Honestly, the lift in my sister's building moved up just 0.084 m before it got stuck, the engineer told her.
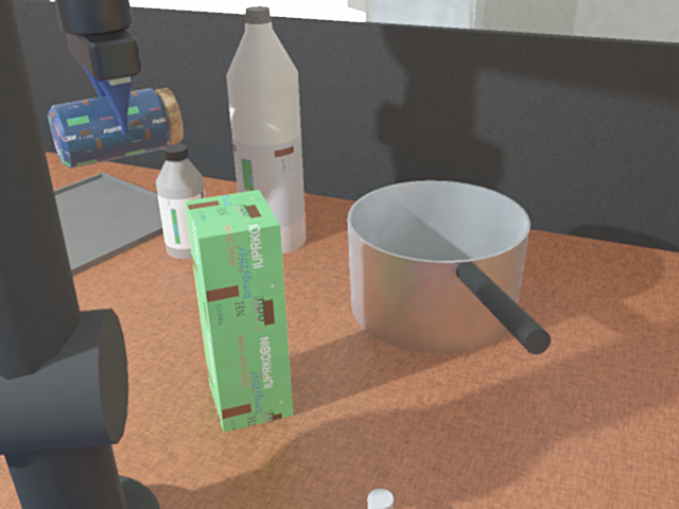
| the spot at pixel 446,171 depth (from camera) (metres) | 1.17 |
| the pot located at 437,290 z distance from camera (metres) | 0.74 |
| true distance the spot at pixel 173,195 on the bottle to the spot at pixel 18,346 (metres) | 0.52 |
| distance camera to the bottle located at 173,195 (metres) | 0.93 |
